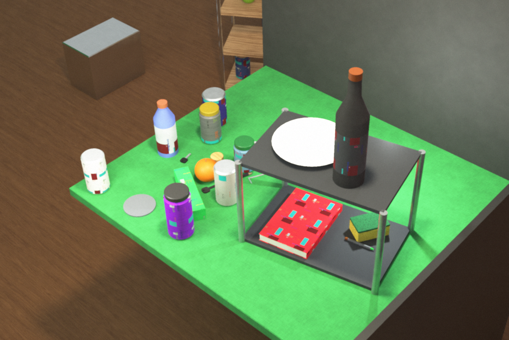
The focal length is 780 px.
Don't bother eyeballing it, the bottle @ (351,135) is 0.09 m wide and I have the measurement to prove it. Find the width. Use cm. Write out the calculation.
Real size = 9.0 cm (from the question)
No estimate is needed, so the answer is 9.0 cm.
